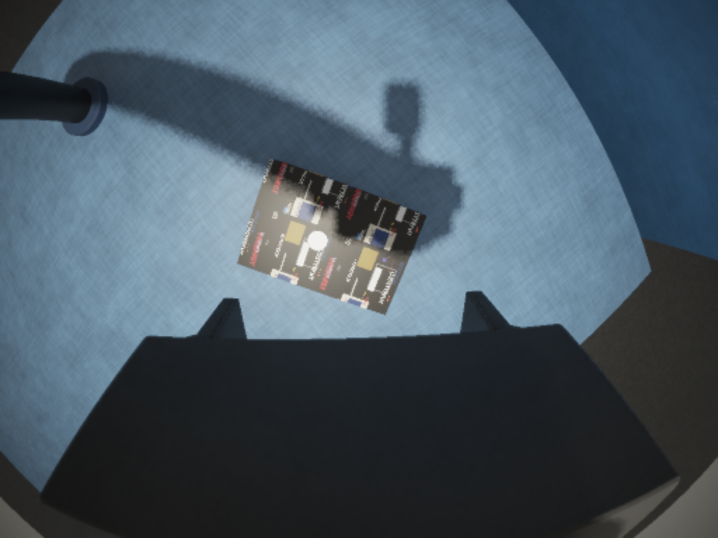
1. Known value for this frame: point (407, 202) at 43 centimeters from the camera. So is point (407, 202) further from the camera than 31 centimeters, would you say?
yes
